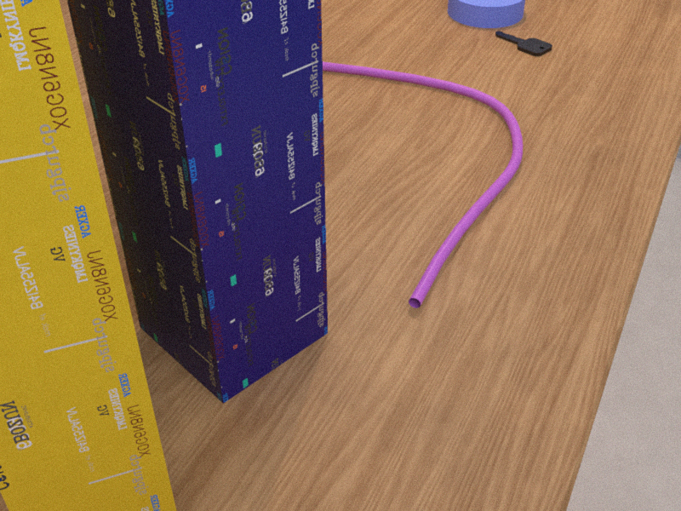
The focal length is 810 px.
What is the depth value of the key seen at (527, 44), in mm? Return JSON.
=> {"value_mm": 671}
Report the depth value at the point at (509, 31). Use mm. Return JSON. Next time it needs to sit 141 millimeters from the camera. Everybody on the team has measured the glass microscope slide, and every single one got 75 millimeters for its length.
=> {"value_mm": 698}
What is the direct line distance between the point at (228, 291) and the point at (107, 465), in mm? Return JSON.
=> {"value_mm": 90}
